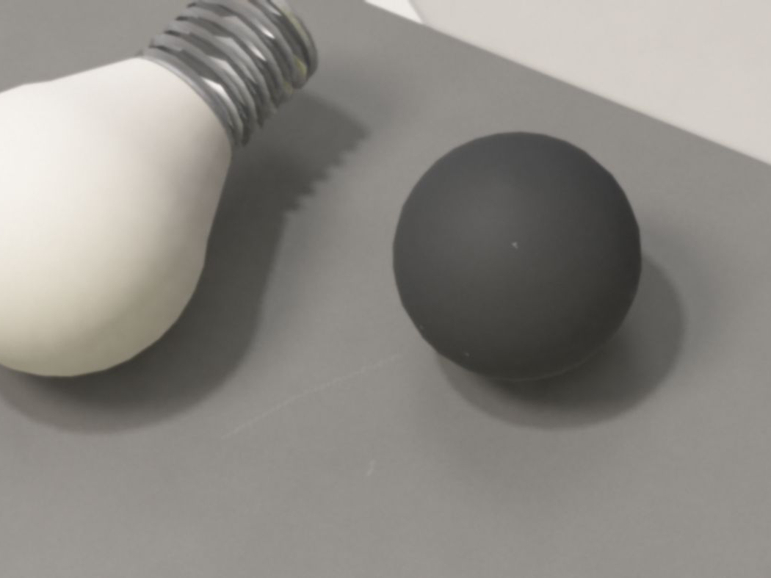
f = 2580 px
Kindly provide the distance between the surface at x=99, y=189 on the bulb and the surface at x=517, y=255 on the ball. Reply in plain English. They're about 70mm apart.
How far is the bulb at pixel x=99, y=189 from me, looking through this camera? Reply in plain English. 429mm.
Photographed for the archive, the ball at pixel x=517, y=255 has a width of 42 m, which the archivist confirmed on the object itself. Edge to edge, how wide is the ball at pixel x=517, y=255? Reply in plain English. That 42 m doesn't fit this picture. I'd estimate 42mm.
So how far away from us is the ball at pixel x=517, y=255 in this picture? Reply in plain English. Close to 423mm.
